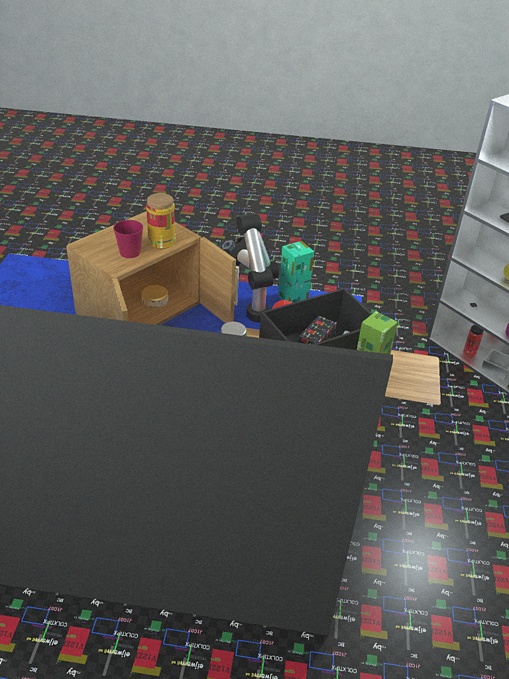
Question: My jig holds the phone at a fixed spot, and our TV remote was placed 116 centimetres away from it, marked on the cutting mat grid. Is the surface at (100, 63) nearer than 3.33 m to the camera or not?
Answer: No.

